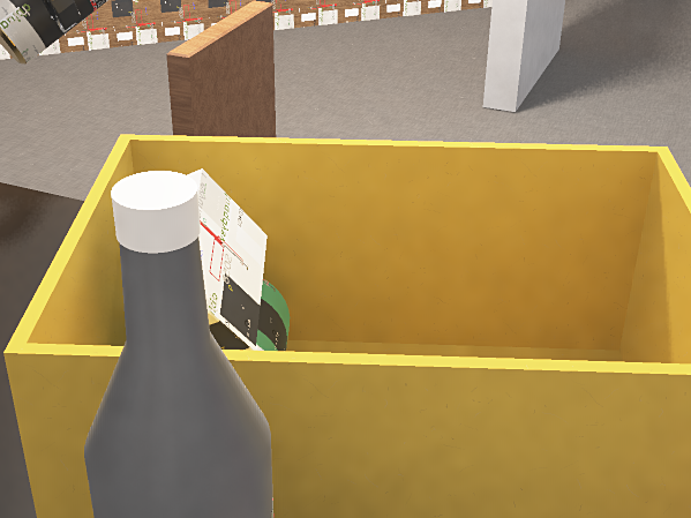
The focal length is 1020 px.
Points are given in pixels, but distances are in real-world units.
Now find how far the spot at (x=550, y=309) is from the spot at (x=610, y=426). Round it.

Roughly 0.27 meters.

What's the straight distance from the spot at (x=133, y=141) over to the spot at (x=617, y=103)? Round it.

approx 2.34 meters

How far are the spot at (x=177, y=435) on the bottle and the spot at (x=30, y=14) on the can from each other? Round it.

Close to 0.76 meters.

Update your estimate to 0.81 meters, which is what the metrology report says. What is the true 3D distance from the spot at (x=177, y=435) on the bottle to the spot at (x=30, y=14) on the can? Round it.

I get 0.81 meters.

